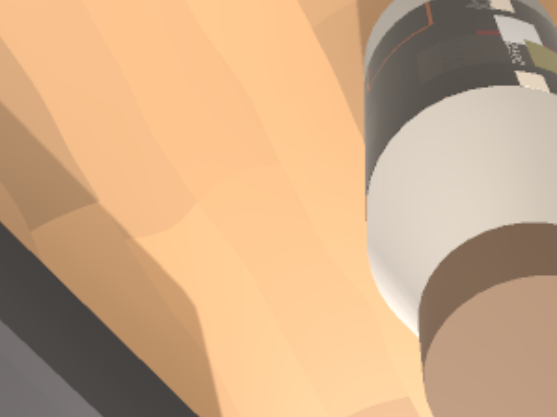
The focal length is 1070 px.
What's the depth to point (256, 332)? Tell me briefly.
Maybe 27 centimetres.

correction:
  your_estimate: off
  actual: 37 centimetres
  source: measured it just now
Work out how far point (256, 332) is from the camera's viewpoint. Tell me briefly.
Depth: 37 centimetres.

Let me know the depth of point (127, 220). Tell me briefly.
That's 35 centimetres.

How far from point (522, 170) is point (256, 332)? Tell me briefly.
18 centimetres

